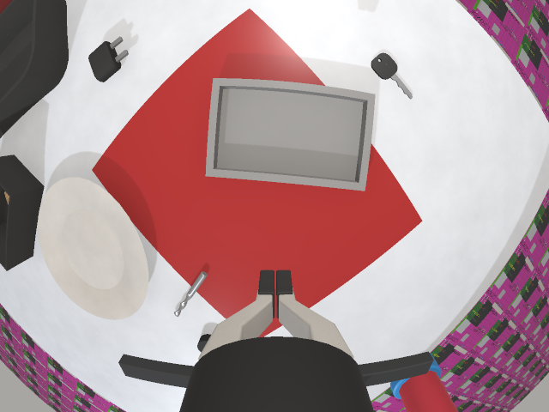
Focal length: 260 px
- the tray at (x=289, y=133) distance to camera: 25 centimeters
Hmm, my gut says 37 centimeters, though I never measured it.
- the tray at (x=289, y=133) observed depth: 25 centimeters
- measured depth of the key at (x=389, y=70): 23 centimeters
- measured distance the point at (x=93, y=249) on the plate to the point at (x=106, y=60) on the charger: 24 centimeters
